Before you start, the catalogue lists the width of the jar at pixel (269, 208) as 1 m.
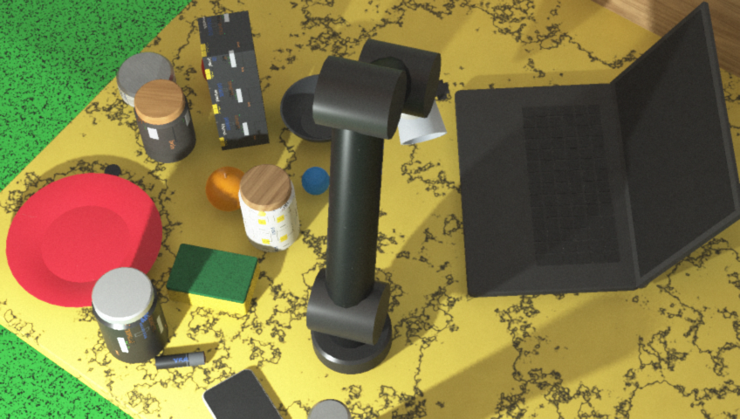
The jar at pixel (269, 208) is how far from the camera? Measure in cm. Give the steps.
1 m can't be right, so I'll go by the picture.
True size ≈ 7.2 cm
Opposite edges: (242, 212), (295, 203)
Apparent size = √((295 − 242)² + (212 − 203)²) = 54 px
Focal length ≈ 1640 px
Distance = focal length × true size ÷ apparent size = 1640 × 7.2 ÷ 54 = 218.7 cm
